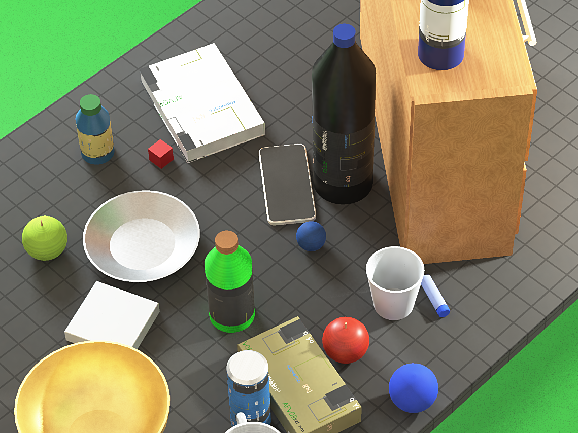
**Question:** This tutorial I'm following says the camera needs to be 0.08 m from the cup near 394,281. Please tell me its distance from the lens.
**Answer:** 2.46 m

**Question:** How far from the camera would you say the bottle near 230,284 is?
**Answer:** 2.34 m

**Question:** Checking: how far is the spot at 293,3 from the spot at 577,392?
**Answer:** 1.03 m

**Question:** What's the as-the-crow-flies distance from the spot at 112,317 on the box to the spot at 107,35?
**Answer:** 1.69 m

